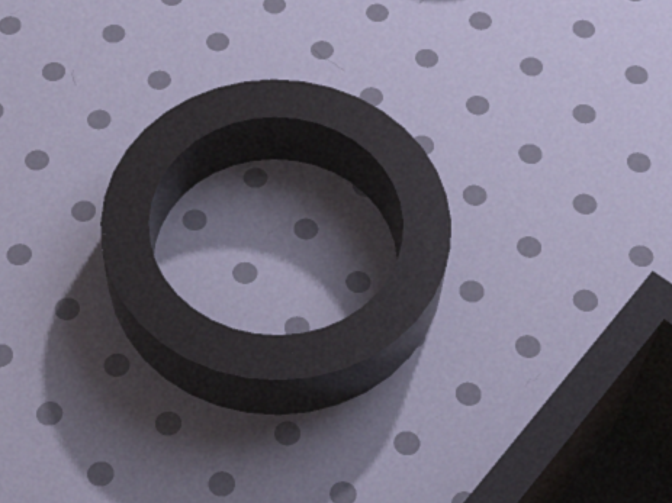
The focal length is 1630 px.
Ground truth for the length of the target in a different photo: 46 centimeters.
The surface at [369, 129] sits 50.4 centimeters from the camera.
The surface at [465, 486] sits 47.2 centimeters from the camera.
